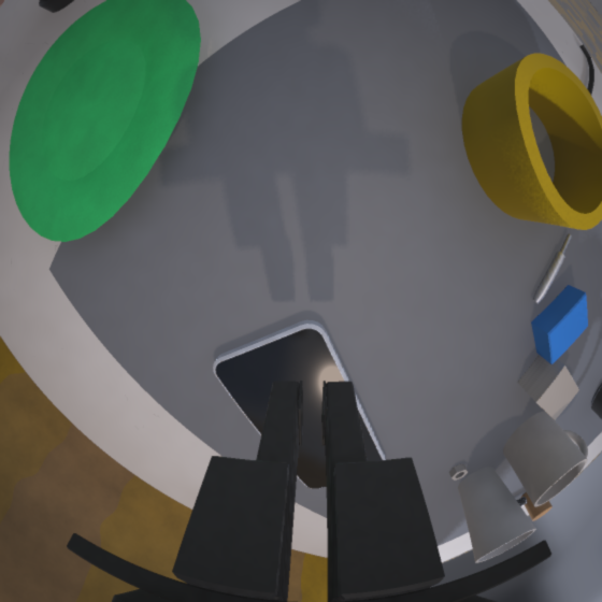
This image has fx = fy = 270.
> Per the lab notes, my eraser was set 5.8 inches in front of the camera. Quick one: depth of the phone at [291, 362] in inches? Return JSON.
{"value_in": 5.7}
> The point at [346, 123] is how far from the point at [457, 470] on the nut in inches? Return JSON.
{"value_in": 11.5}
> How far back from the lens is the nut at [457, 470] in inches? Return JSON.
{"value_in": 7.4}
